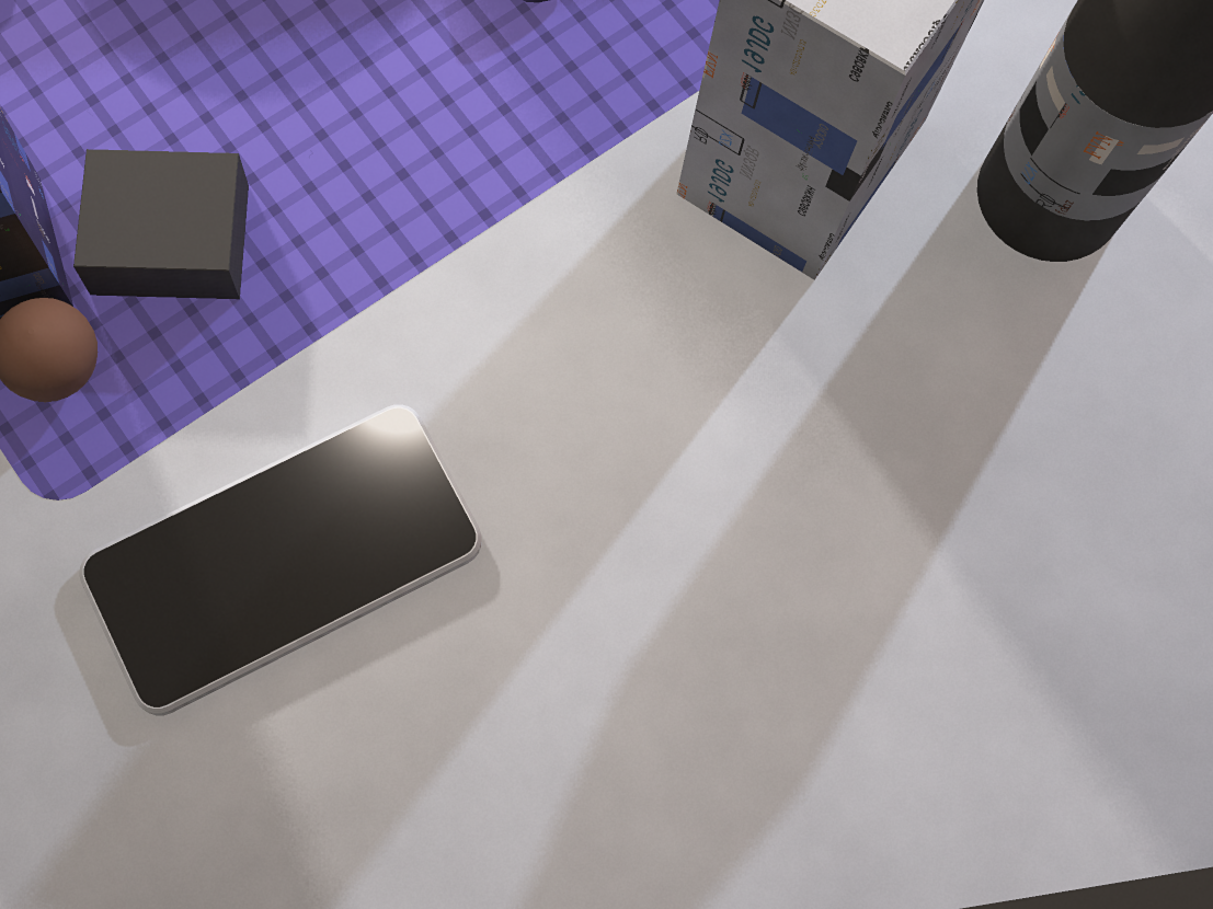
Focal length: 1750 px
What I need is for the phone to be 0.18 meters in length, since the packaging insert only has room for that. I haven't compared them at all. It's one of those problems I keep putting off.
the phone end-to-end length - 0.14 meters
